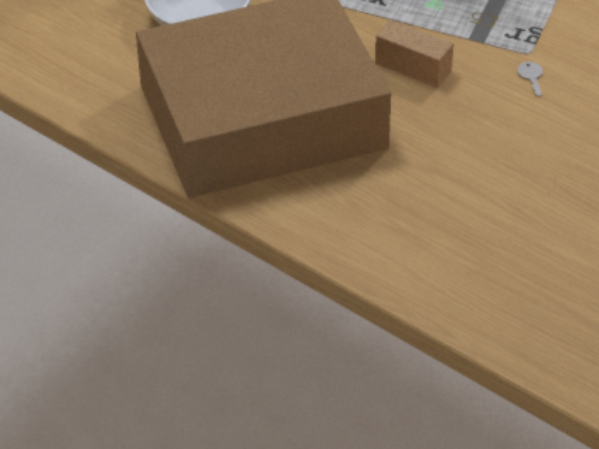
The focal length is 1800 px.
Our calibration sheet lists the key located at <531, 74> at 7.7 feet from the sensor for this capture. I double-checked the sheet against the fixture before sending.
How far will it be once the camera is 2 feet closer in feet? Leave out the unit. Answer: 5.7
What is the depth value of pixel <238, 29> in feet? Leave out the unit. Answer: 7.5
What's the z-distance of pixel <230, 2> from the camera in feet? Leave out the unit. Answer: 8
